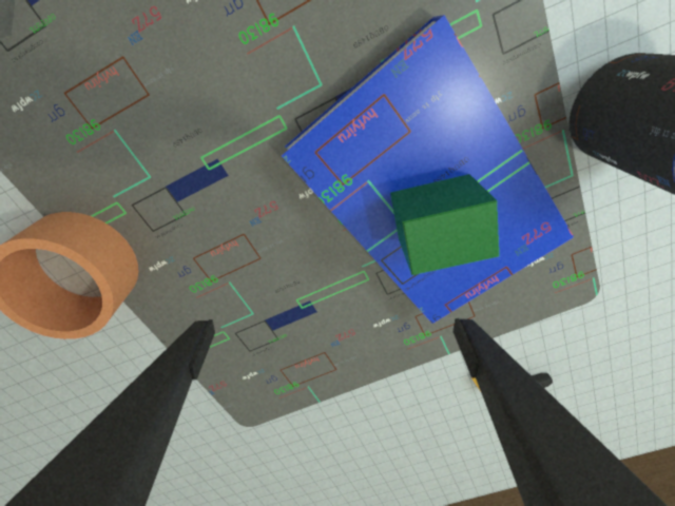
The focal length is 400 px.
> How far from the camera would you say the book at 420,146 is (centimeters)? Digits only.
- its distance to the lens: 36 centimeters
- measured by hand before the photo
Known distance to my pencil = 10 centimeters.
36
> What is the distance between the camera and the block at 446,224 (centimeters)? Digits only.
32
